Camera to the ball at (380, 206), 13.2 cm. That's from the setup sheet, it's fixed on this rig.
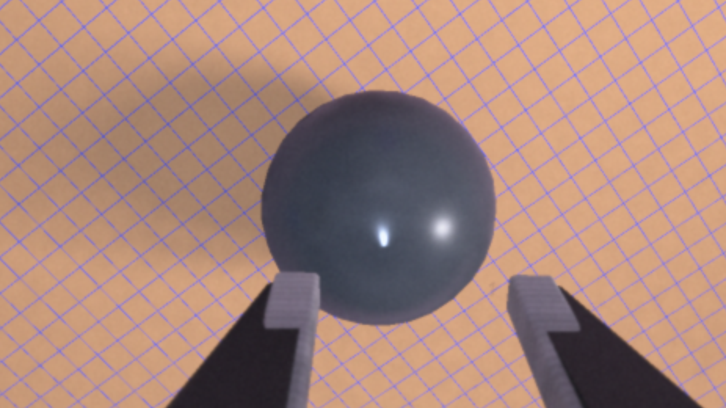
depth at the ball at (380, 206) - 13.2 cm
